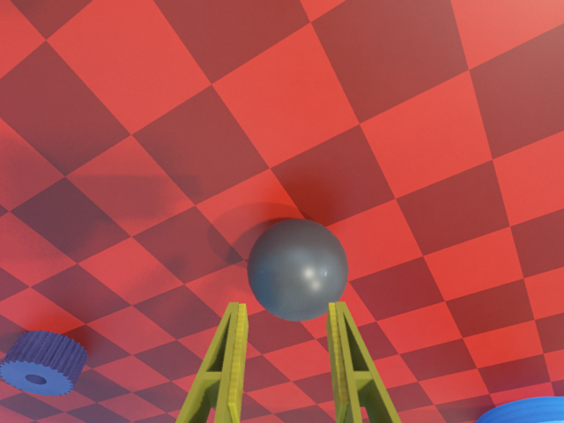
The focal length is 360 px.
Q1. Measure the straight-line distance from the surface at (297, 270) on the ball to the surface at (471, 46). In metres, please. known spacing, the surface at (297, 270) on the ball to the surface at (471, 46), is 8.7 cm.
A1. 0.087 m.

